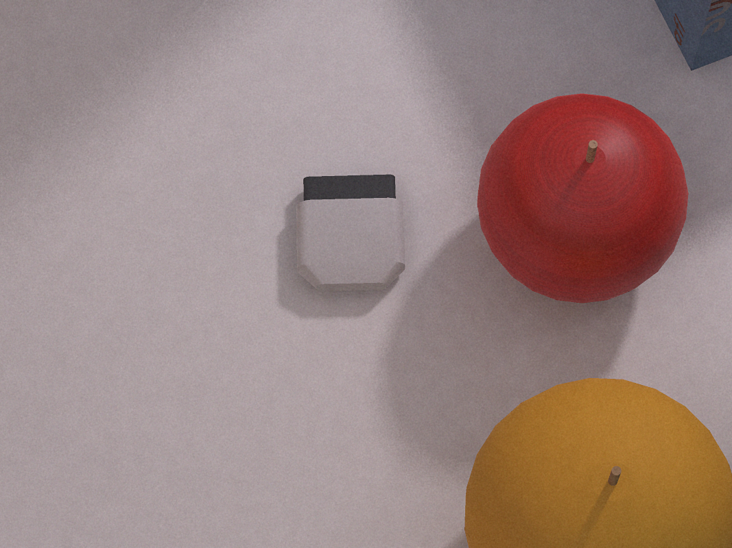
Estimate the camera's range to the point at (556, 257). approximately 60 cm
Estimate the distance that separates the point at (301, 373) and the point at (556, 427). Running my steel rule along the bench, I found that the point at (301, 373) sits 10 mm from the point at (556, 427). 10 mm can't be right. It looks like about 10.3 cm.
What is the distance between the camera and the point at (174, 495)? approximately 62.2 cm
